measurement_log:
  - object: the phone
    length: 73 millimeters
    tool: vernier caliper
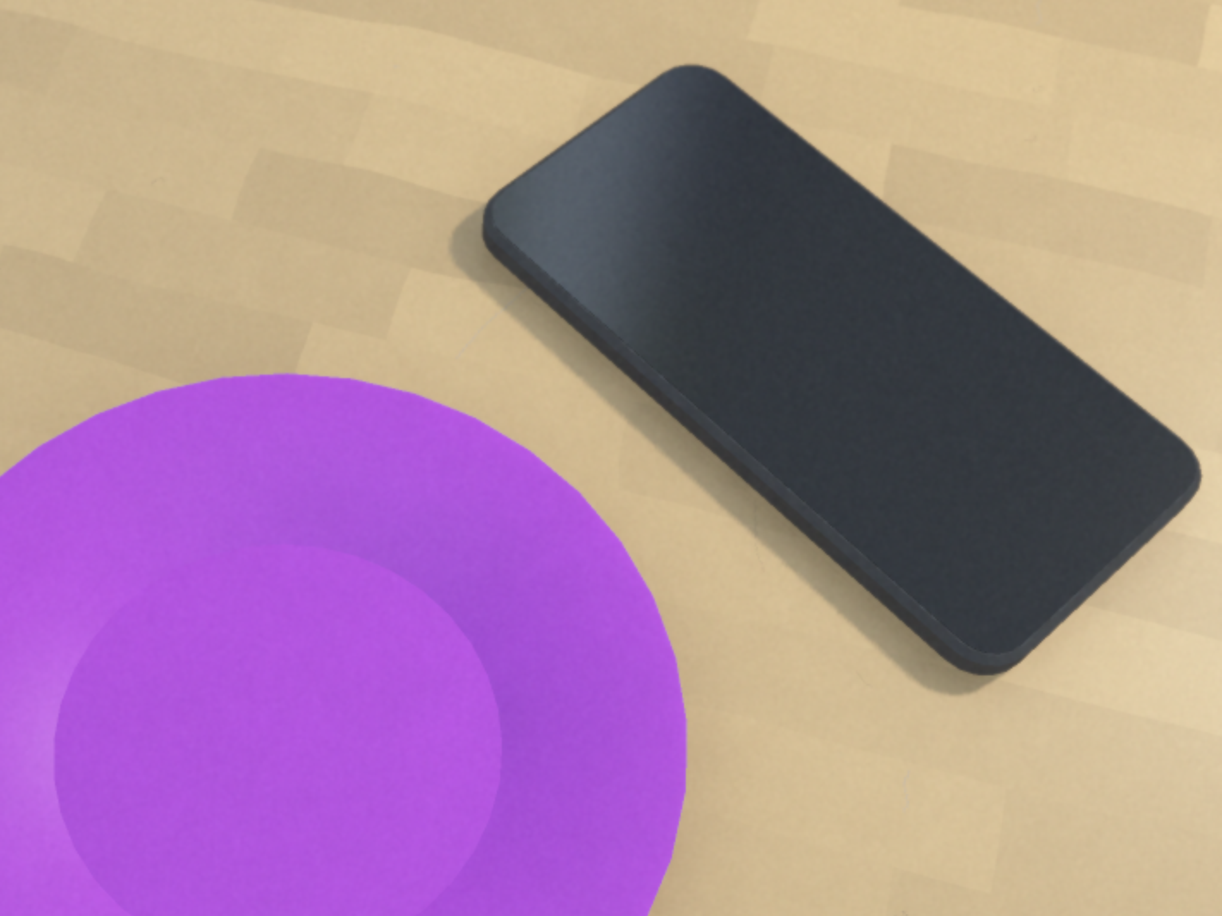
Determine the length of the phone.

73 millimeters

